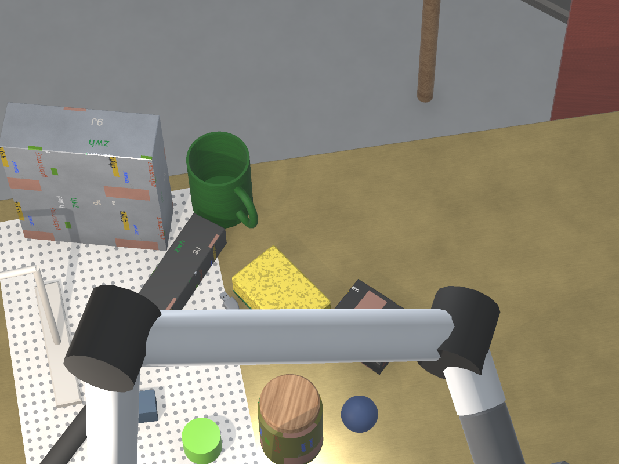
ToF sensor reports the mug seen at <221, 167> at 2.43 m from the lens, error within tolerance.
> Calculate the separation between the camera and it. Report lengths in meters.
2.43 m
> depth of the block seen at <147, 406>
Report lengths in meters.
2.27 m
